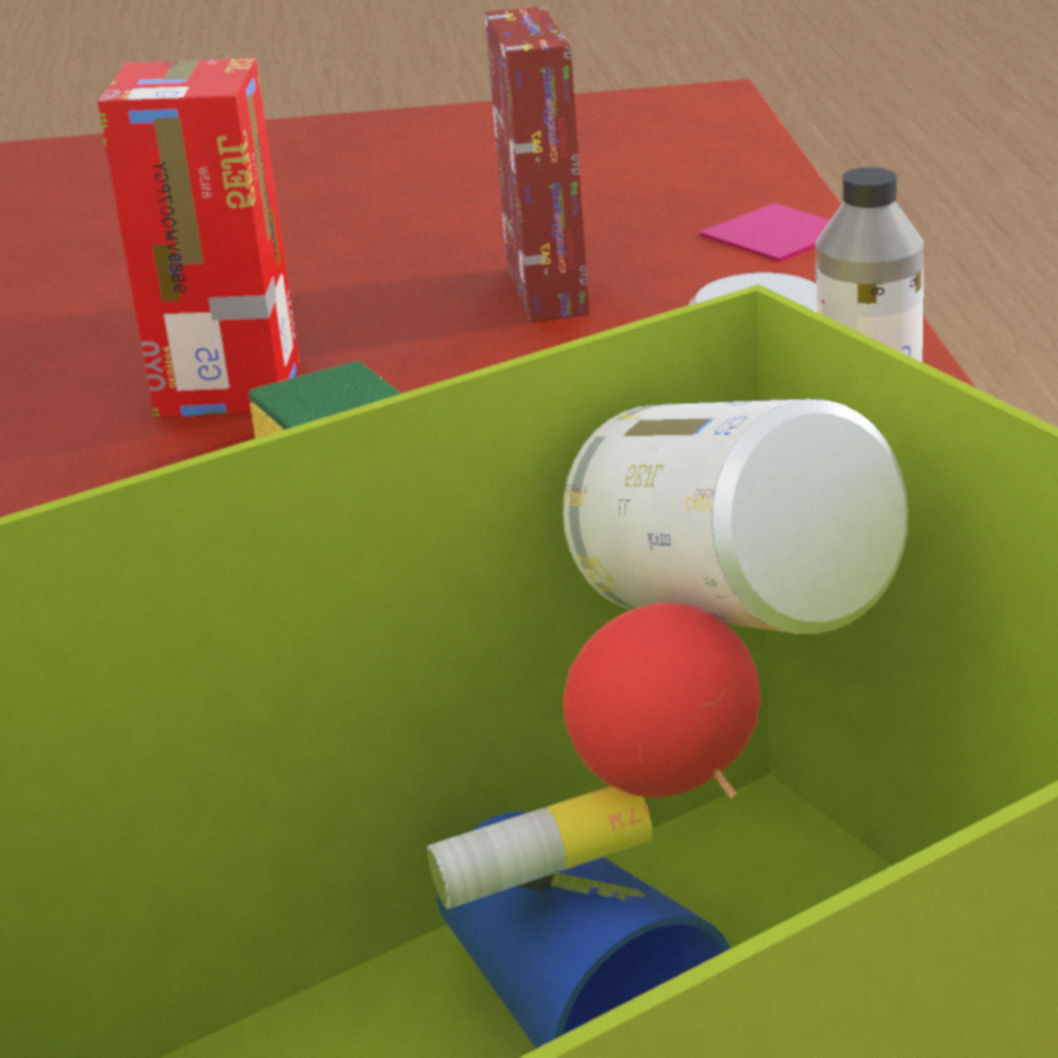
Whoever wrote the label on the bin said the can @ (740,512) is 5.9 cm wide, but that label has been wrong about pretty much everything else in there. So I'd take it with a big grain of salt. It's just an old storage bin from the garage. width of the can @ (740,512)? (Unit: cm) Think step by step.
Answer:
Distance from the camera ≈ 66.6 cm
Edge pixels: (735, 403), (735, 624)
Span in pixels = 624 - 403 = 221 px
Focal length ≈ 2100 px
True span = distance from the camera * span in pixels / focal length = 66.6 * 221 / 2100 = 7.0 cm
